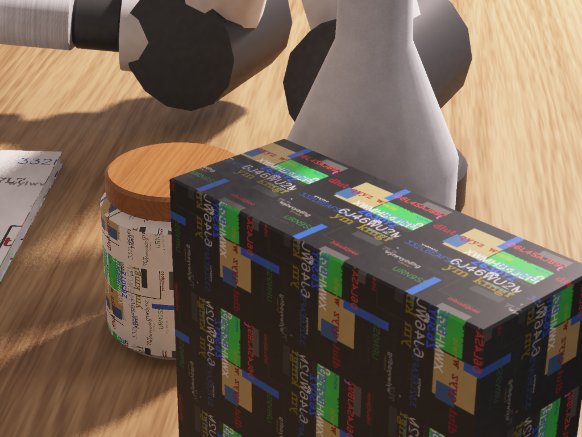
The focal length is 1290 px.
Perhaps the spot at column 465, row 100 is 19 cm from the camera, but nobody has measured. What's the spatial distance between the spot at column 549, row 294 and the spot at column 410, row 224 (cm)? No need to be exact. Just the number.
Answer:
6
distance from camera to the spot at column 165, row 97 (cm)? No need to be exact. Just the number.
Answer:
104
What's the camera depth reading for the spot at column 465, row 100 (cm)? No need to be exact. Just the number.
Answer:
114
